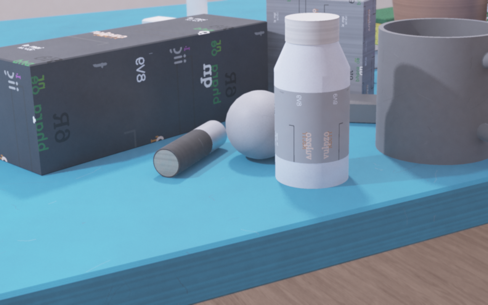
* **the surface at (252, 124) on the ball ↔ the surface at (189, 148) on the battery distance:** 4.1 cm.
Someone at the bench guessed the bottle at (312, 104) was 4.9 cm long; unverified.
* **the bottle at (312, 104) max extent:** 9.8 cm.
